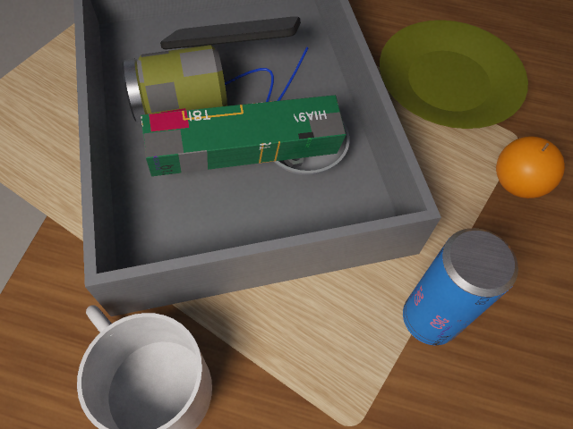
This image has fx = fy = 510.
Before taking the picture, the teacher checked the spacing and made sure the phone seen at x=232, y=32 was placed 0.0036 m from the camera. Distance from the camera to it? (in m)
0.0036 m can't be right. It looks like about 0.547 m.
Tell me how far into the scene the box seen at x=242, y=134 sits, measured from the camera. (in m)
0.481 m
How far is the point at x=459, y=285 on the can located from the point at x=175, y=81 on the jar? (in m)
0.338 m
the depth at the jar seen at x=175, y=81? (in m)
0.514 m
